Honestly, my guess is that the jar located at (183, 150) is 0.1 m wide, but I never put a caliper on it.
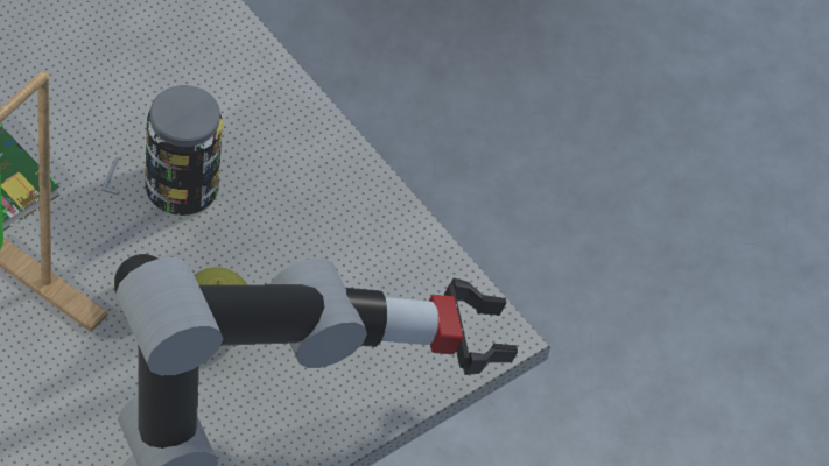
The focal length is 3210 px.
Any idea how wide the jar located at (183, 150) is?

In reality, the jar located at (183, 150) is 0.08 m wide.

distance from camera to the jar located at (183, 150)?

The distance between the lens and the jar located at (183, 150) is 3.64 m.

